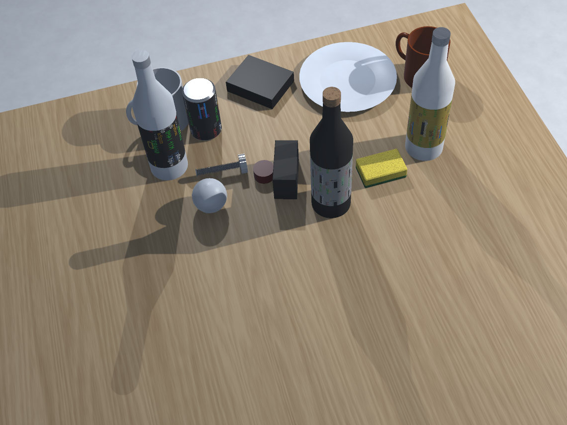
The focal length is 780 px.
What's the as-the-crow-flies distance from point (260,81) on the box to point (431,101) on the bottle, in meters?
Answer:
Straight line: 0.41 meters.
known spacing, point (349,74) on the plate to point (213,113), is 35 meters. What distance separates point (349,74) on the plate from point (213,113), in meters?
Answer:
That 35 meters doesn't fit this picture. I'd estimate 0.33 meters.
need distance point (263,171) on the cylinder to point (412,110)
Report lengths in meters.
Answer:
Roughly 0.31 meters.
